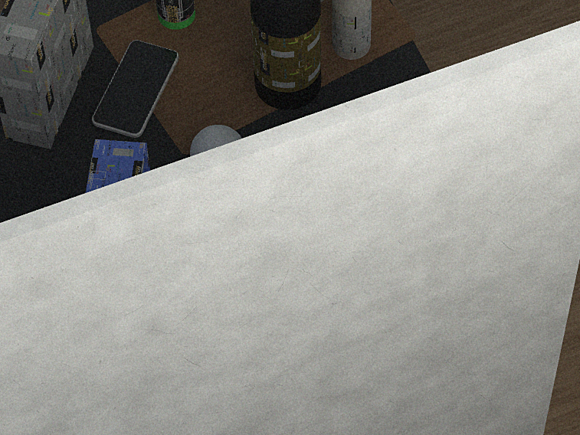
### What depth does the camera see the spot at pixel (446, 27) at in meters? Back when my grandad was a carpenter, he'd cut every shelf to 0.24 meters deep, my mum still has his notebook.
3.76 meters

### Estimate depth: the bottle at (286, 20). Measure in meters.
2.43 meters

